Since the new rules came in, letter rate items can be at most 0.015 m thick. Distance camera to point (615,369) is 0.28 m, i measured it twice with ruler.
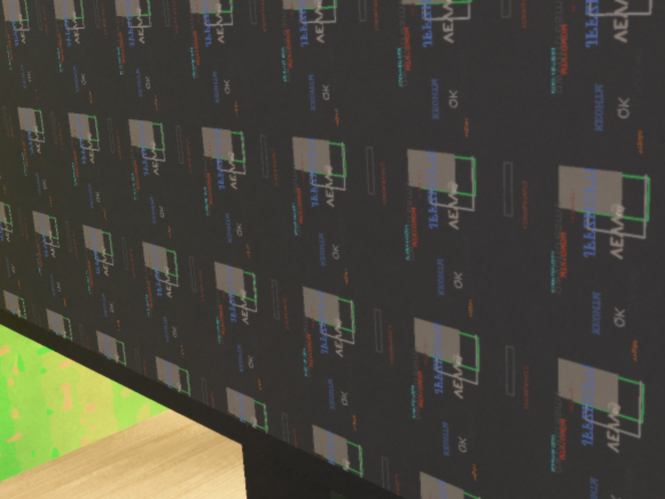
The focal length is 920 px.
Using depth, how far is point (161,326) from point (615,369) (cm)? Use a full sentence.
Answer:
The straight-line distance between point (161,326) and point (615,369) is 26.7 cm.
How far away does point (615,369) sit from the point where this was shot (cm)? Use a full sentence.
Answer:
Point (615,369) is at a depth of 28 cm.
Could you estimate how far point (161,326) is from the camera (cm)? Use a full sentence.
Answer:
In camera coordinates, point (161,326) has a depth of 48.1 cm.
